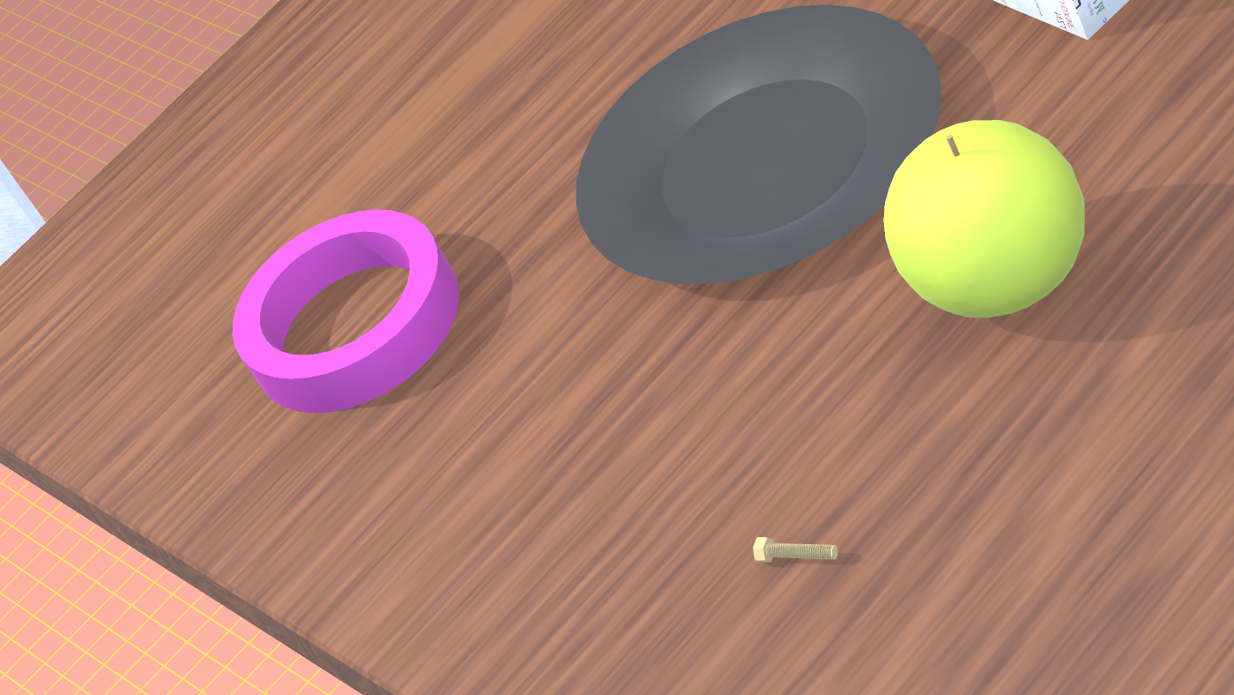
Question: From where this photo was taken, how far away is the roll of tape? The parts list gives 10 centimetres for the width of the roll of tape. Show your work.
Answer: Real size ≈ 10.0 cm, as given
Edge pixels: (251, 372), (440, 251)
Size in the image = sqrt((440 - 251)^2 + (372 - 251)^2) = 224 px
Focal length ≈ 3130 px
Depth = focal length * real size / size in the image = 3130 * 10.0 / 224 = 139.7 cm
